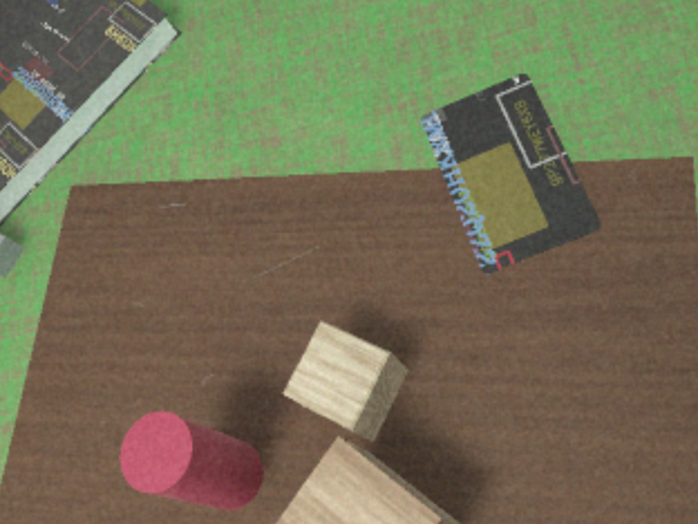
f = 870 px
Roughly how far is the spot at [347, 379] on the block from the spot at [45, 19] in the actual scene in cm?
I get 28.3 cm.
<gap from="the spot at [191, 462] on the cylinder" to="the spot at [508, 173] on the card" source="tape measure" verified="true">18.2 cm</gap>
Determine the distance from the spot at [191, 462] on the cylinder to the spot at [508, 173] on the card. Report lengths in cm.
Using the given value, 18.2 cm.
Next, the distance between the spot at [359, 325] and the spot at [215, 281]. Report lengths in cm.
7.5 cm
